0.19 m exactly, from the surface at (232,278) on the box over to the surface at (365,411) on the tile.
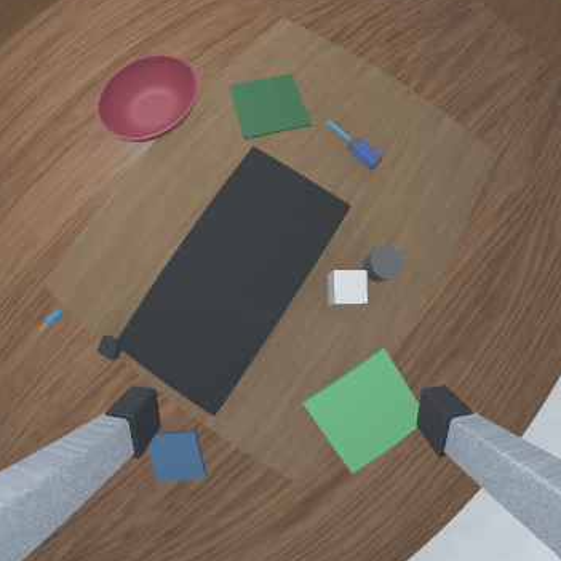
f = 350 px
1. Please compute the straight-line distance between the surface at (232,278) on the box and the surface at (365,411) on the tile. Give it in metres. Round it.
0.19 m.
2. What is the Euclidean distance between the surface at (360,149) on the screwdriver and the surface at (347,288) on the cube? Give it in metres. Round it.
About 0.15 m.
